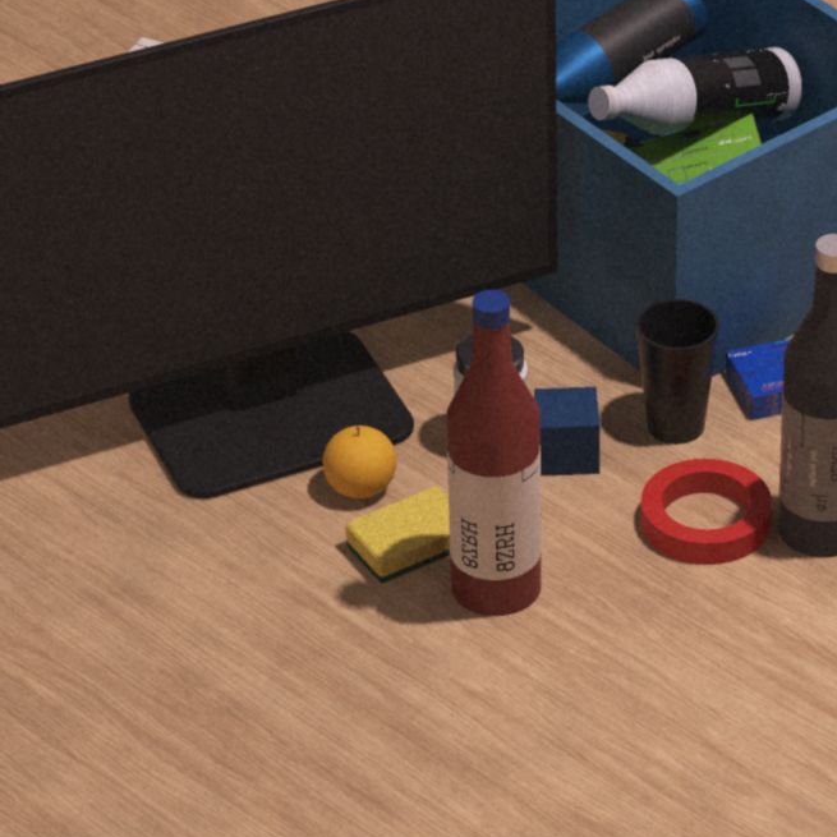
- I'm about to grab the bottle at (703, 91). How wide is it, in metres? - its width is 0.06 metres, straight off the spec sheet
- It's 0.06 metres.
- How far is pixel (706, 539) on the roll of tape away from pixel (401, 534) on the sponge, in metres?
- 0.24 metres
